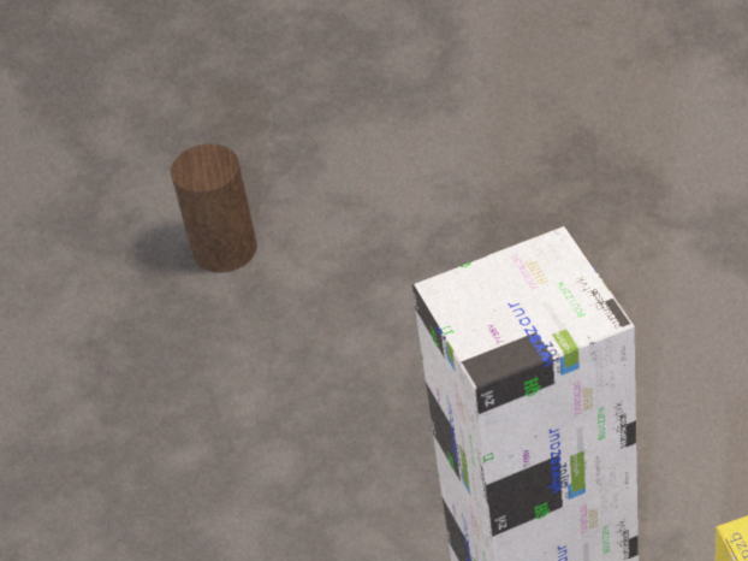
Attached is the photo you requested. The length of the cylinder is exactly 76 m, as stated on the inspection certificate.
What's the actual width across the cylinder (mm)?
38 mm

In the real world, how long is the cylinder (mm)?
Roughly 76 mm. The 76 m figure must have the wrong number or unit.

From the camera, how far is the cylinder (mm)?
1124 mm

